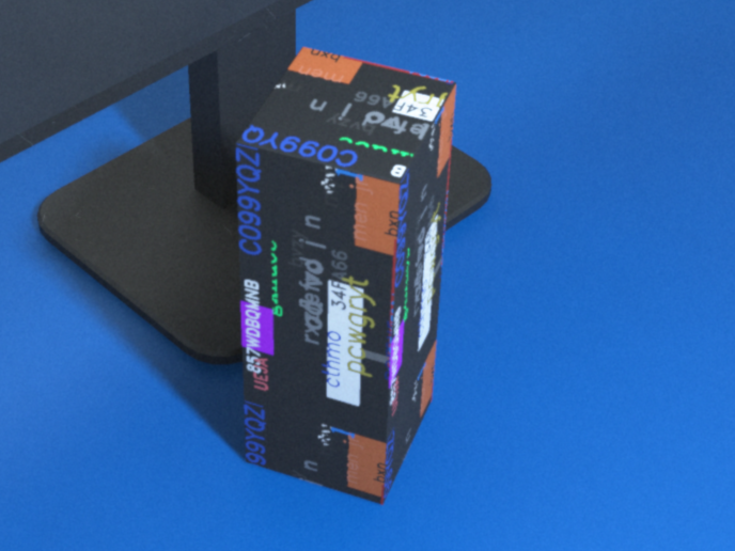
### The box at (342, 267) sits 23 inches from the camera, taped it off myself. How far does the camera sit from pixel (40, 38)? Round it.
That's 25 inches.

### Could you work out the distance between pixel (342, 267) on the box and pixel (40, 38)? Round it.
It comes to 6 inches.

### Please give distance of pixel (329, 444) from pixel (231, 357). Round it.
3 inches

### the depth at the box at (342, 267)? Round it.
It's 23 inches.

